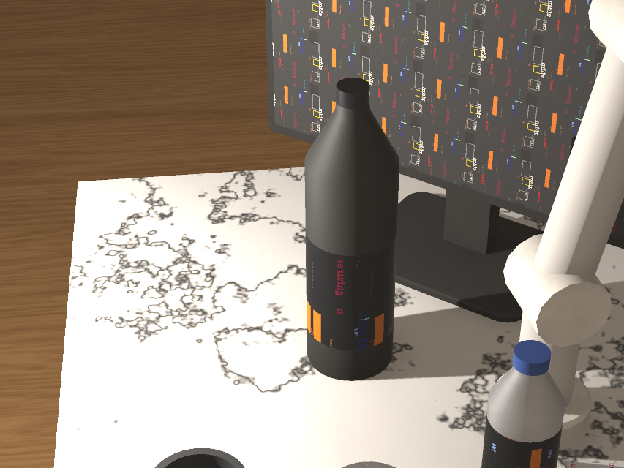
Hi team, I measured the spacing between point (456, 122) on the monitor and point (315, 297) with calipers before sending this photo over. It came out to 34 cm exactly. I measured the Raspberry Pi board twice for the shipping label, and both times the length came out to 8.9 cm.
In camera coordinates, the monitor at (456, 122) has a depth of 174.7 cm.
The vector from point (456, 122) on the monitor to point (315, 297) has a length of 34 cm.
